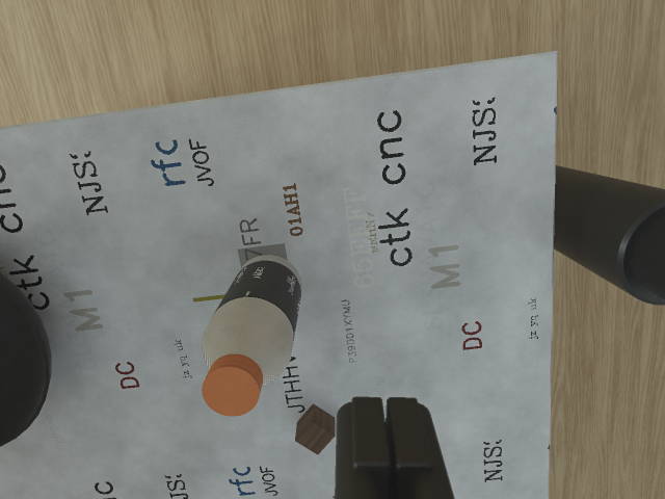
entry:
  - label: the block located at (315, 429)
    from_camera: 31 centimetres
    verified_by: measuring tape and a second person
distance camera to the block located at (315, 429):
31 centimetres
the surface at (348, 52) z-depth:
79.1 centimetres
